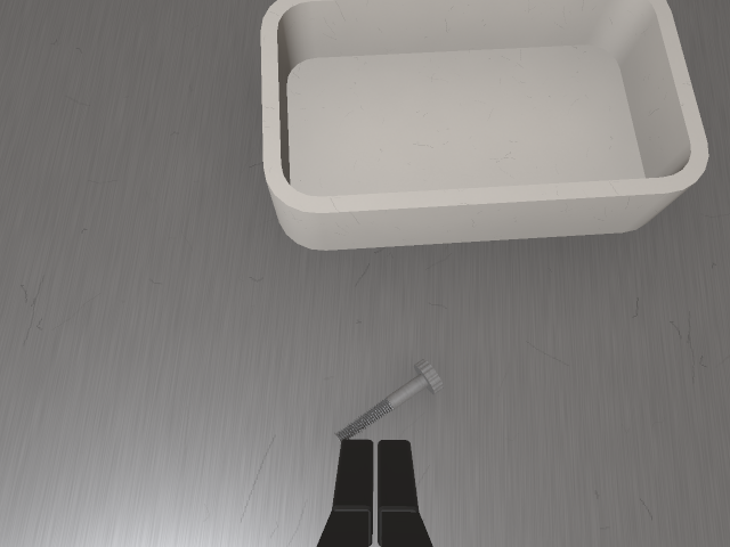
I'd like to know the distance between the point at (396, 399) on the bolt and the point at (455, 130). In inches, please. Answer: 4.2
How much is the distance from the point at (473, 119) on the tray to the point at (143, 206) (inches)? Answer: 5.2
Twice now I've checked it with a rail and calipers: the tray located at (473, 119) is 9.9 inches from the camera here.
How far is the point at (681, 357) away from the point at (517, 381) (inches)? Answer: 2.5
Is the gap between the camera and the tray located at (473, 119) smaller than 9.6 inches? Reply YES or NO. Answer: NO
